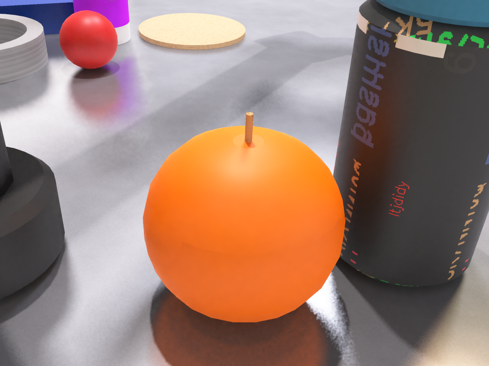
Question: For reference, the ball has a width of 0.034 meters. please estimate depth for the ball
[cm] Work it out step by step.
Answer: True size ≈ 3.4 cm, as given
Edge pixels: (59, 39), (117, 39)
Apparent size = 117 - 59 = 58 px
Focal length ≈ 530 px
Distance = focal length · true size / apparent size = 530 · 3.4 / 58 = 31.1 cm
